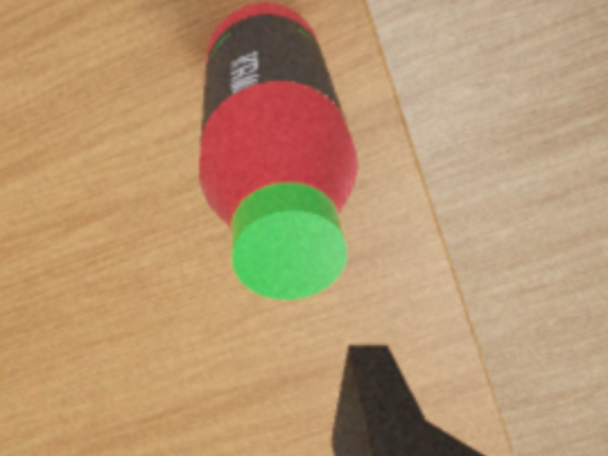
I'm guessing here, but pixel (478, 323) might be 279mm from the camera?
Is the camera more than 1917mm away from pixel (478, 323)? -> No
